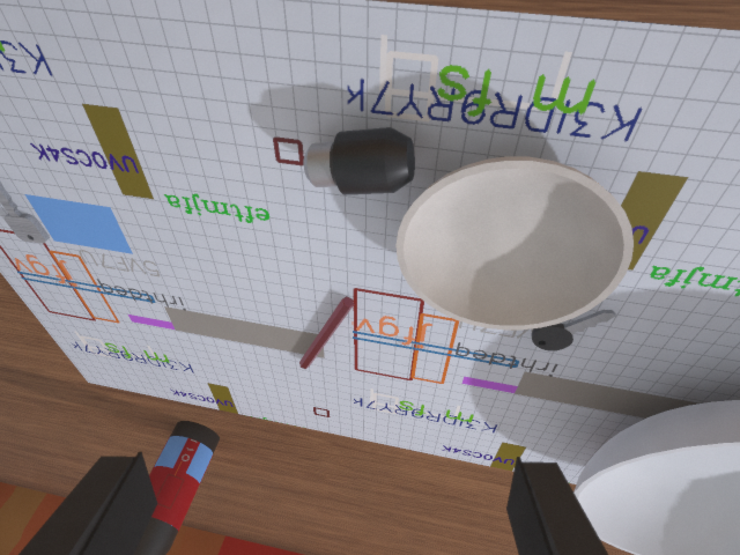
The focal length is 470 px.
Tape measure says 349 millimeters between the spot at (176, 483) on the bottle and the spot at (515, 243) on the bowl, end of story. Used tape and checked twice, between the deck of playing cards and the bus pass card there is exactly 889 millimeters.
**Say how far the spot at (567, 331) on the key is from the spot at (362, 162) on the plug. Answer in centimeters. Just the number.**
13.9

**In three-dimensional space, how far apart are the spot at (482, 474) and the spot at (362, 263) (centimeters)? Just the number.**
24.1

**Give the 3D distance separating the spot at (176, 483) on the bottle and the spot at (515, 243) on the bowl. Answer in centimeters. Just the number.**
34.9

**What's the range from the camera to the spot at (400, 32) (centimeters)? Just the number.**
15.3

